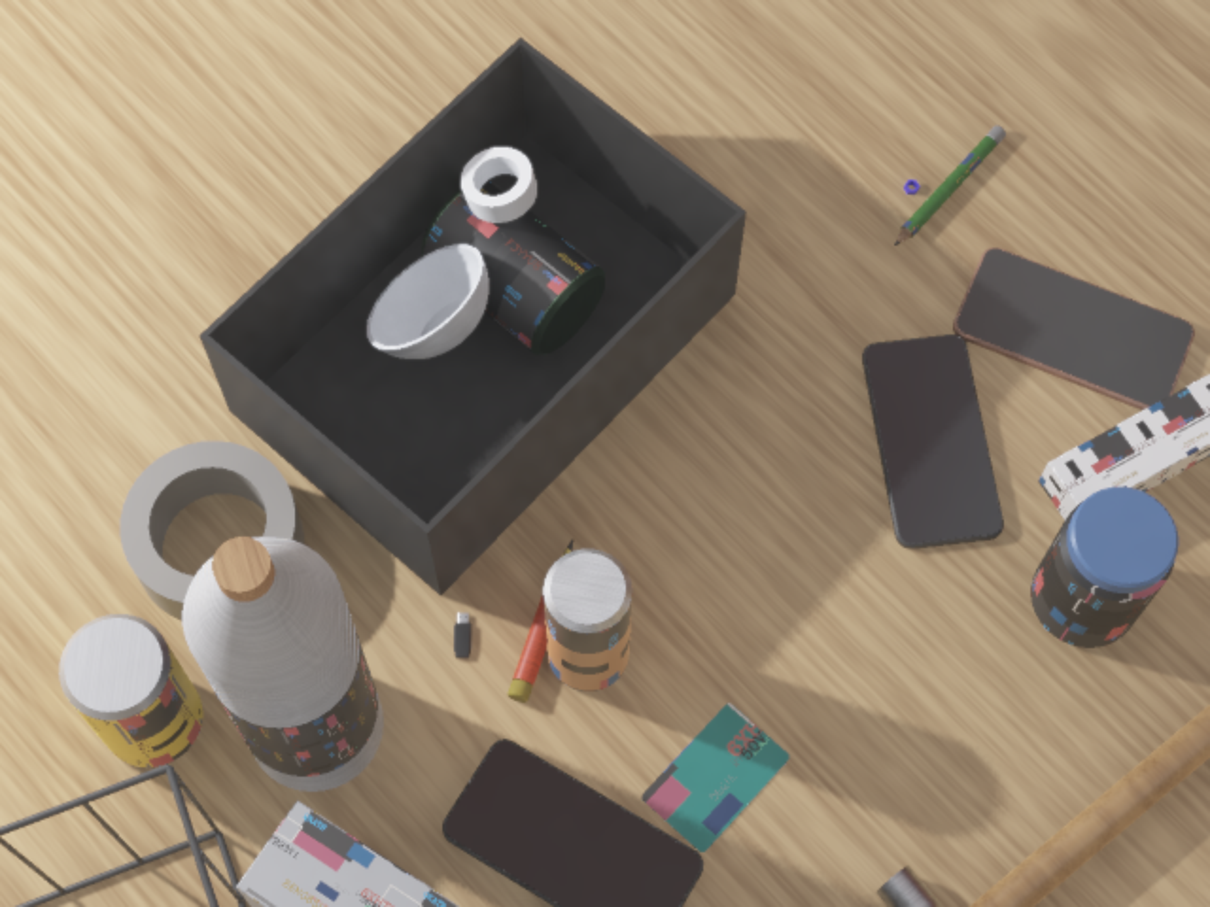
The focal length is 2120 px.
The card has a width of 0.05 m.
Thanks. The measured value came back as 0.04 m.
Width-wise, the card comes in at 0.04 m.
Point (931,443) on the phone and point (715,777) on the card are 0.21 m apart.
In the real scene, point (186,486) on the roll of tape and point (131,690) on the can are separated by 0.15 m, point to point.
